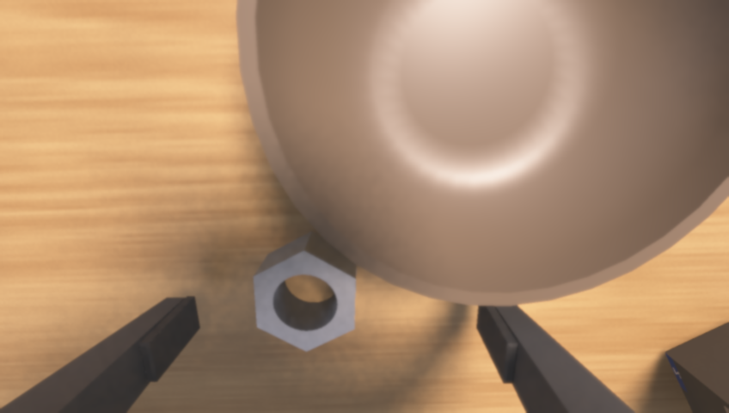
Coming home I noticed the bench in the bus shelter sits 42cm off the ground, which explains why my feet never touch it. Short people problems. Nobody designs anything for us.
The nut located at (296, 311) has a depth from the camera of 9.4cm.
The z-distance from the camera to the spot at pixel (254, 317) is 10.3cm.
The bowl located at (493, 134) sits 8.3cm from the camera.
